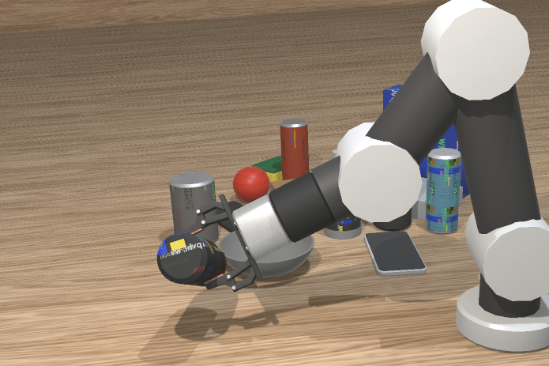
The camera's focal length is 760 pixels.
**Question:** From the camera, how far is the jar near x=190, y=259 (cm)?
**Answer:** 88.2 cm

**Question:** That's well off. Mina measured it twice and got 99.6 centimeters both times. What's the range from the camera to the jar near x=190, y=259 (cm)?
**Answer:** 99.6 cm

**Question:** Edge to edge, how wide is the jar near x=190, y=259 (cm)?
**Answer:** 6.5 cm

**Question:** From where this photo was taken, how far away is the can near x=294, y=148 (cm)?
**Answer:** 163.8 cm

